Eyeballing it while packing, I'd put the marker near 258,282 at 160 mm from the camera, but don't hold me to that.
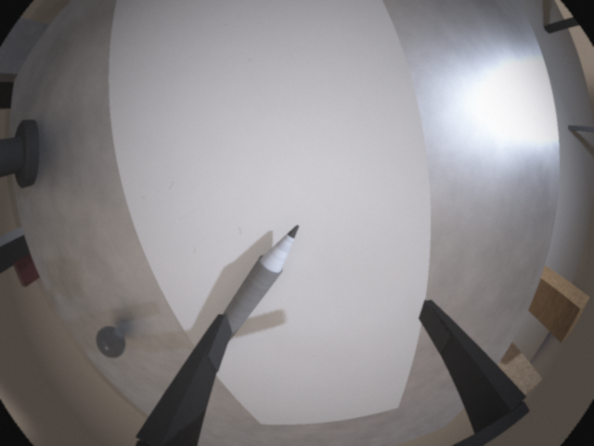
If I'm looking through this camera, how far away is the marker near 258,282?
about 121 mm
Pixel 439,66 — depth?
about 92 mm
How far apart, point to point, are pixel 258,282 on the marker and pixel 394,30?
about 182 mm
